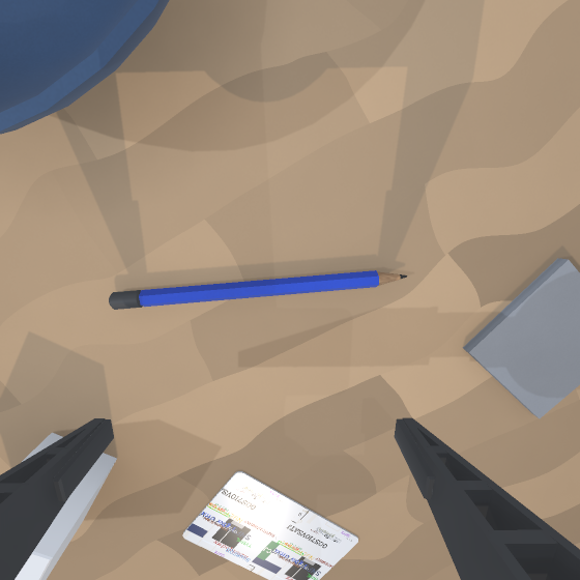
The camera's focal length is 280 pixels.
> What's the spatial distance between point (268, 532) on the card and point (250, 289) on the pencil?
I get 14.2 centimeters.
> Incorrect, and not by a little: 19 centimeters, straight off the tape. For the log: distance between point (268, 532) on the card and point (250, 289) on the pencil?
19 centimeters, going by the figure you gave.
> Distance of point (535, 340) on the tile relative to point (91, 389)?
I get 28.1 centimeters.
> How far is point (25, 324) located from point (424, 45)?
I get 26.4 centimeters.
